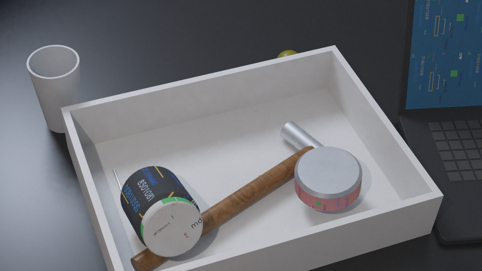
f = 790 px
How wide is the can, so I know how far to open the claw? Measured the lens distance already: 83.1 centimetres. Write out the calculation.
Distance from the camera = 83.1 cm (as stated)
Edge pixels: (294, 178), (361, 178)
Apparent size = 361 - 294 = 67 px
Physical size = distance from the camera · apparent size / focal length = 83.1 · 67 / 790 = 7.0 cm
